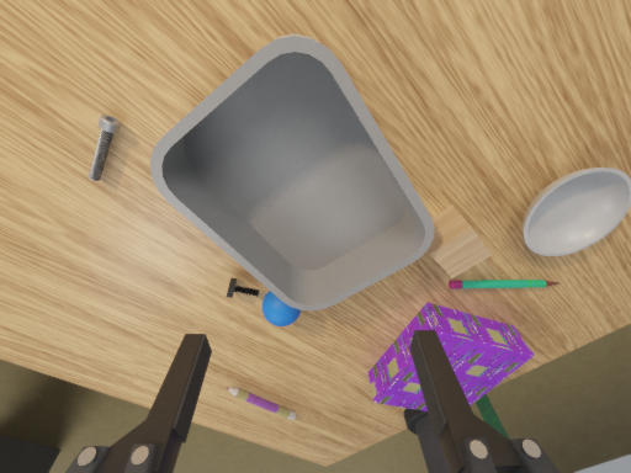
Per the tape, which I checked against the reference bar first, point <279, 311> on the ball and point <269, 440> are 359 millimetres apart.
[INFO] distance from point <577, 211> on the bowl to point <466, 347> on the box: 169 millimetres.
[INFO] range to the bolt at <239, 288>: 305 millimetres.
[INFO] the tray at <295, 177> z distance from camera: 250 millimetres.
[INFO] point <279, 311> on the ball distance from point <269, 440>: 359 millimetres.
